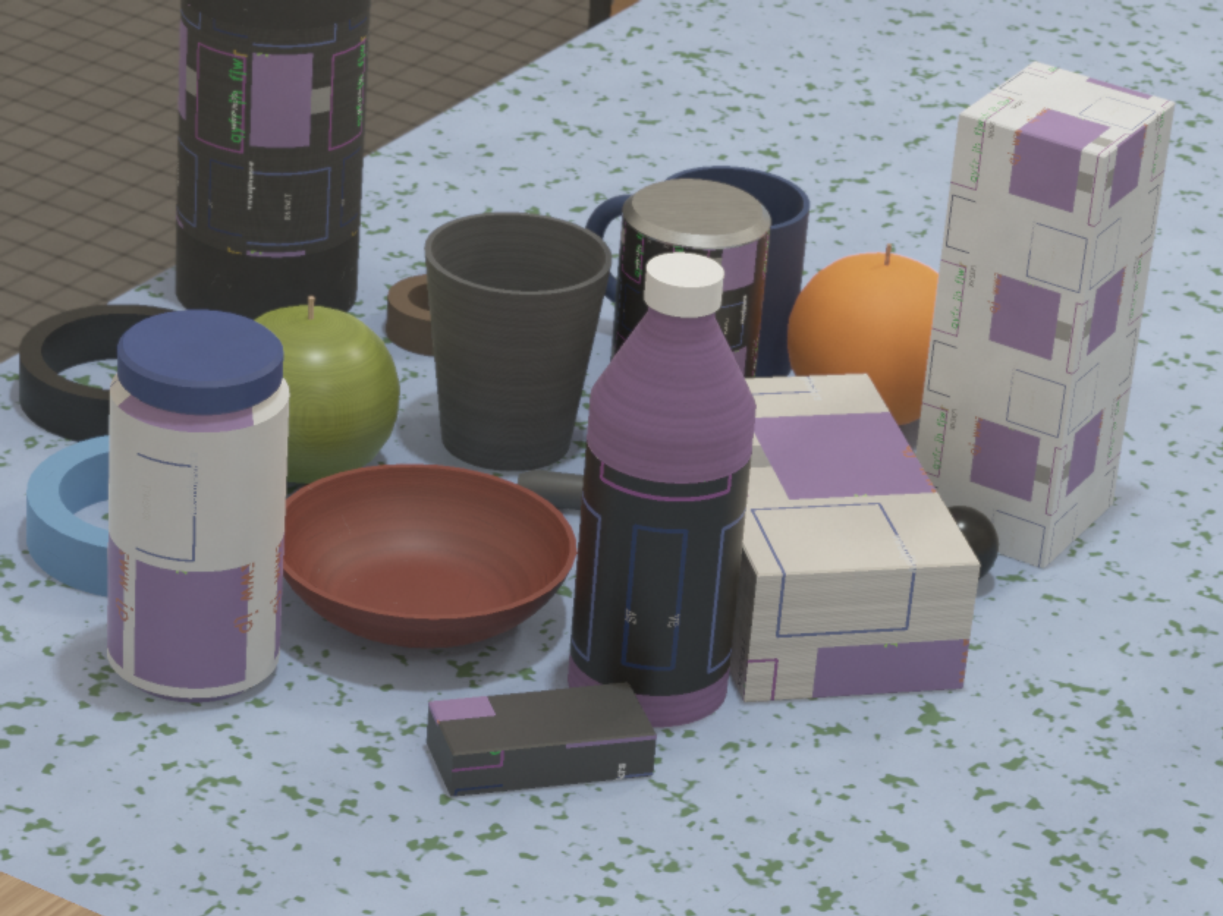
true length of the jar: 0.16 meters
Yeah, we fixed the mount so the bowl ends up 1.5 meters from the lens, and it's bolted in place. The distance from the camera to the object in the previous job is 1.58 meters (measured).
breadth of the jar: 0.06 meters
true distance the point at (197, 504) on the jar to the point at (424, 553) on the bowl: 0.16 meters
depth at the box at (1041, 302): 1.49 meters
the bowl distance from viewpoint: 1.5 meters
